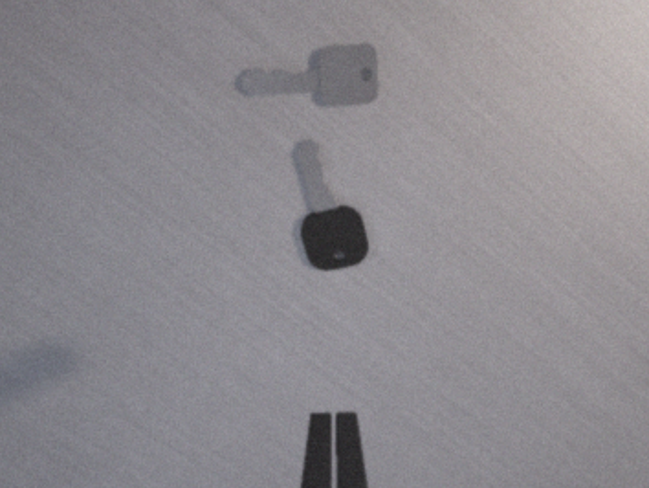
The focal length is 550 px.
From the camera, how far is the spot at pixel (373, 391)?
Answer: Roughly 8.7 in
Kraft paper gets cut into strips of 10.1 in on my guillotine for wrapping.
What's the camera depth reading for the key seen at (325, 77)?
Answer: Roughly 6.9 in
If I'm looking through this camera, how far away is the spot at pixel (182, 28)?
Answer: Roughly 6.9 in
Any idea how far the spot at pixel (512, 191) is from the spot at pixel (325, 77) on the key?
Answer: Roughly 2.9 in
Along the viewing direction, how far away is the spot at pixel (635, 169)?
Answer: Roughly 7.2 in
